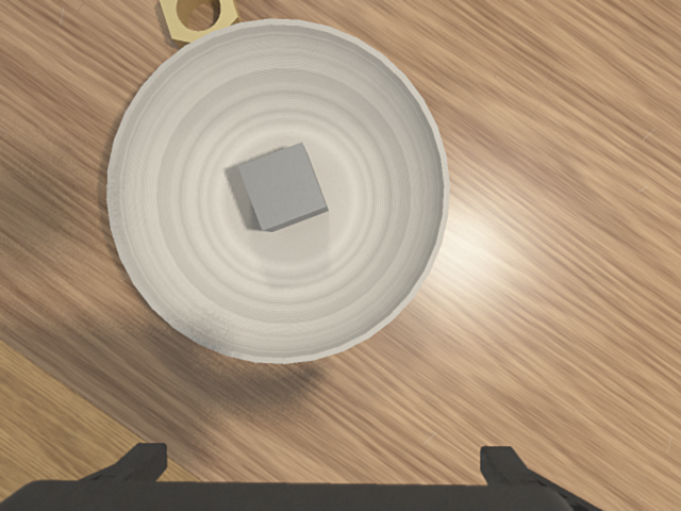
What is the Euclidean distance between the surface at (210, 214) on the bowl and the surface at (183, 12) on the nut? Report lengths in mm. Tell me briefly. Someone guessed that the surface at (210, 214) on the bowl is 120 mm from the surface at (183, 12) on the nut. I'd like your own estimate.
Straight line: 117 mm.
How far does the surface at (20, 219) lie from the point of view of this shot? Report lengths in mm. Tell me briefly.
Depth: 303 mm.
